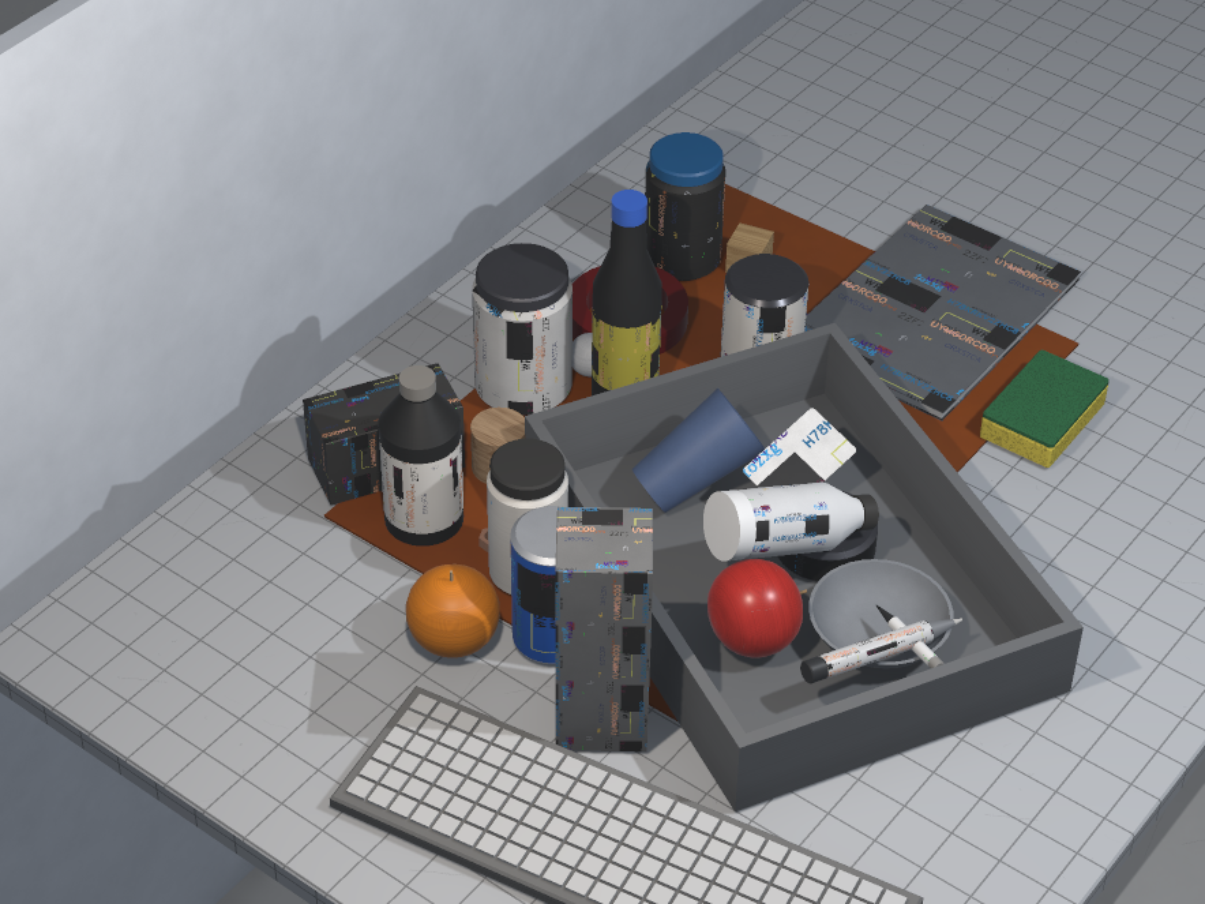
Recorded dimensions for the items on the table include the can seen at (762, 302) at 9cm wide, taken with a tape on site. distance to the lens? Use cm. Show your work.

Actual span = 9.0 cm (given)
Opposite edges: (724, 305), (806, 305)
Apparent span = 806 − 724 = 82 px
Focal length ≈ 2540 px
Distance from the camera = focal length × actual span ÷ apparent span = 2540 × 9.0 ÷ 82 = 278.8 cm
